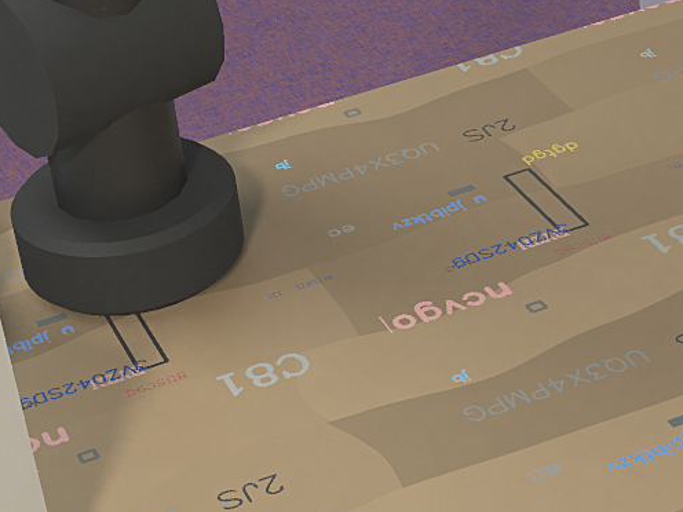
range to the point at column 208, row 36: 786 mm
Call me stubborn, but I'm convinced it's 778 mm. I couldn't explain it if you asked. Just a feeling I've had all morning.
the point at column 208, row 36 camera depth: 786 mm
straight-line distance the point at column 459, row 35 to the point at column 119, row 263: 1557 mm
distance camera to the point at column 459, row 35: 2318 mm
